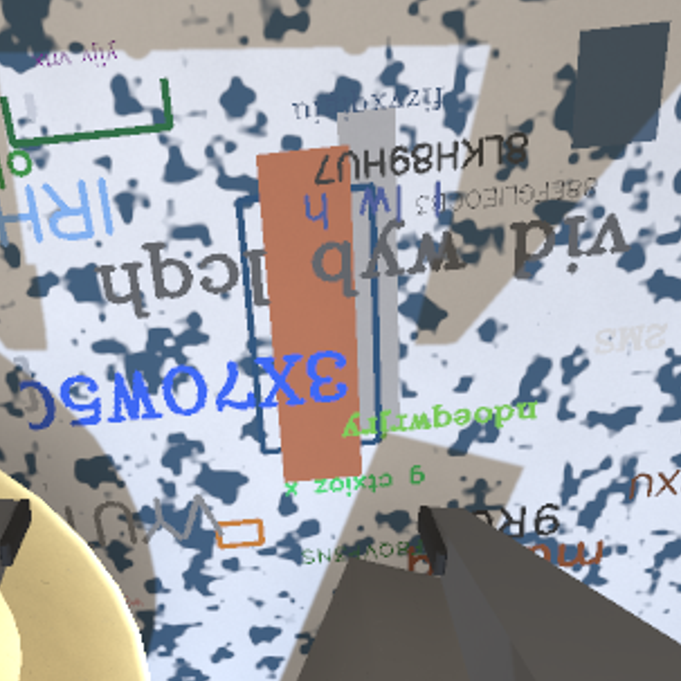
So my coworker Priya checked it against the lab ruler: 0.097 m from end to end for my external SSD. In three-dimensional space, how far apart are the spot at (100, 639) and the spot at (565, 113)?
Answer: 0.155 m
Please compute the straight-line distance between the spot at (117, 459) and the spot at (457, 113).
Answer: 0.106 m
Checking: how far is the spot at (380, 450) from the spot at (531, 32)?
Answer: 0.094 m
